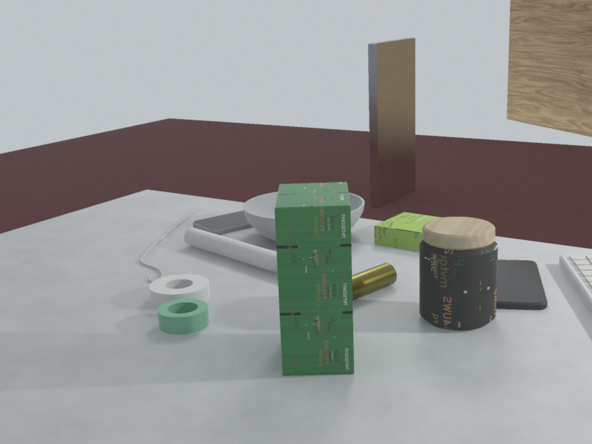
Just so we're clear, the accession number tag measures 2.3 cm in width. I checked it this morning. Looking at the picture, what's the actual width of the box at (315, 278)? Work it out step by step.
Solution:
Depth ≈ 70.9 cm
Edge pixels: (278, 279), (351, 278)
Apparent size = √((351 − 278)² + (279 − 278)²) = 73 px
Focal length ≈ 810 px
Physical size = depth × apparent size ÷ focal length = 70.9 × 73 ÷ 810 = 6.4 cm
